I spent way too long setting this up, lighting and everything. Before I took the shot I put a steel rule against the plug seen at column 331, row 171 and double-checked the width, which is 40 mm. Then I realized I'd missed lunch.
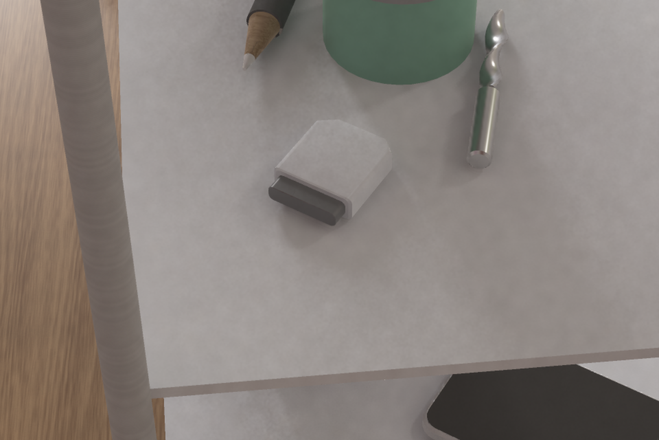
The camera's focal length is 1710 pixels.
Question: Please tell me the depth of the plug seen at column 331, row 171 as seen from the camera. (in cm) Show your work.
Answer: True size = 4.0 cm (given)
Endpoints: (296, 143), (366, 199)
Size in the image = √((366 − 296)² + (199 − 143)²) = 90 px
Distance from the camera = focal length × true size ÷ size in the image = 1710 × 4.0 ÷ 90 = 76.0 cm
